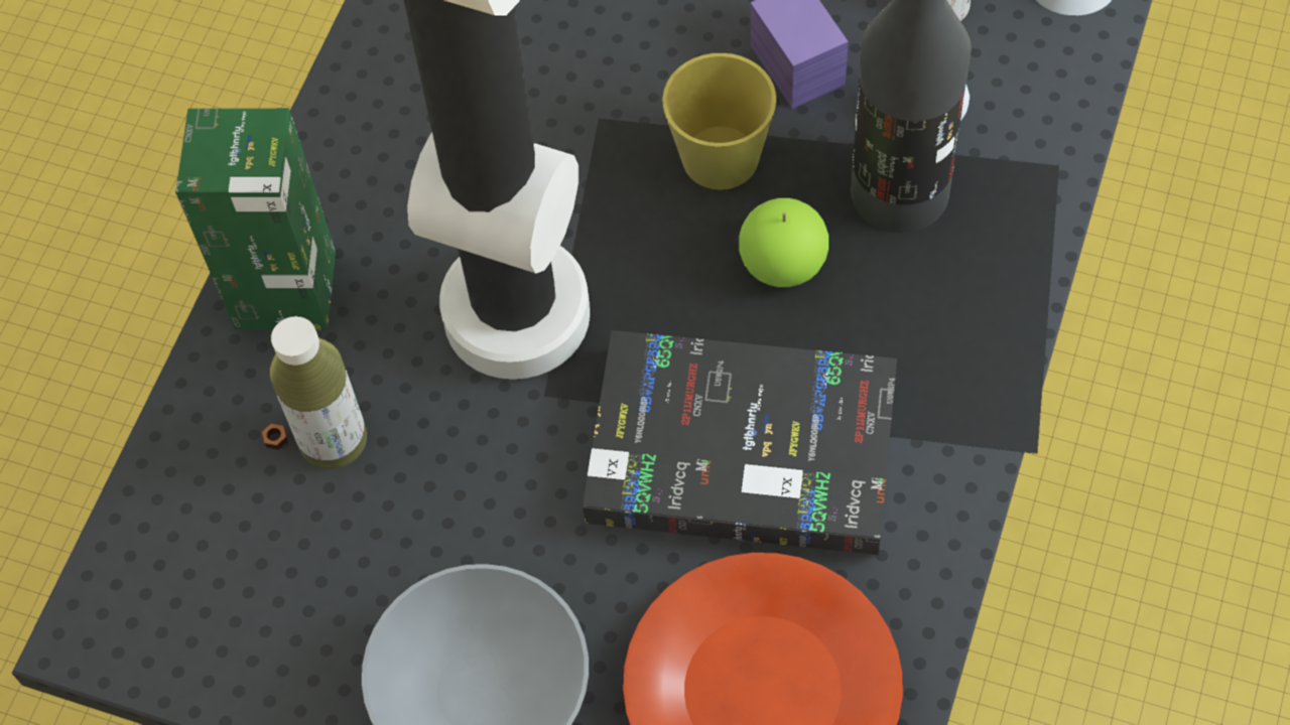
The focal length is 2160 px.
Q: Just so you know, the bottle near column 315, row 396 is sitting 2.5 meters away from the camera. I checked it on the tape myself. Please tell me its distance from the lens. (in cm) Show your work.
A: Distance from the camera = 250.0 cm, as given
So the depth is 250.0 cm.
